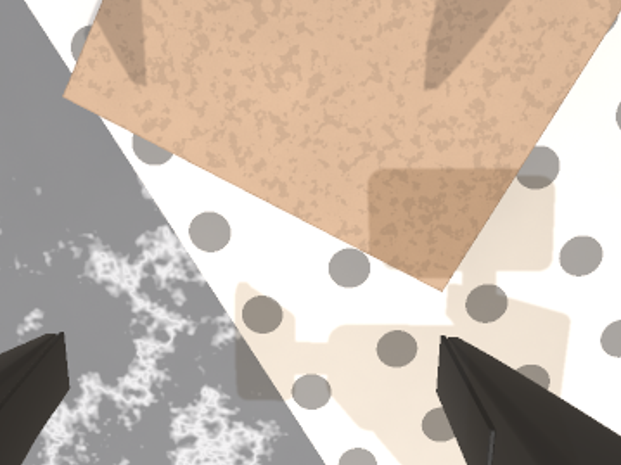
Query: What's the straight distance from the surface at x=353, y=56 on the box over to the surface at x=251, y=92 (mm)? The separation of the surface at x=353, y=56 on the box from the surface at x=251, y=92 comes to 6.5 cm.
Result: 65
